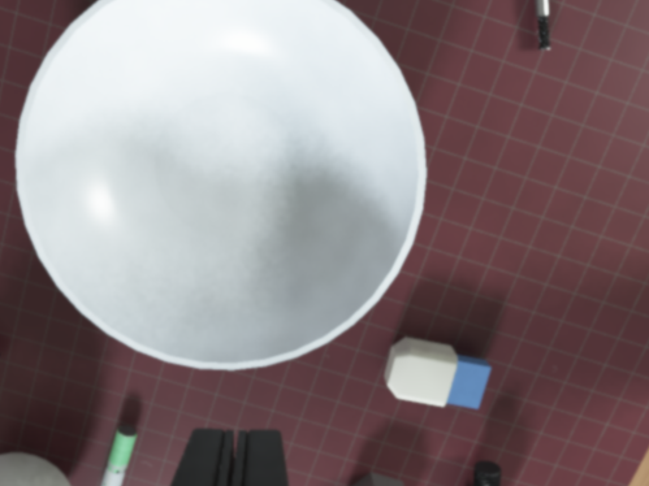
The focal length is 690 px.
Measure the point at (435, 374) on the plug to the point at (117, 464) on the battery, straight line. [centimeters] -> 17.2cm
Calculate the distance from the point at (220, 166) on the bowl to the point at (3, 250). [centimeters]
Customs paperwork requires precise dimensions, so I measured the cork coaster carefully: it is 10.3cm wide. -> 11.8cm
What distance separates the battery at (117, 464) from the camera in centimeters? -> 35.4cm
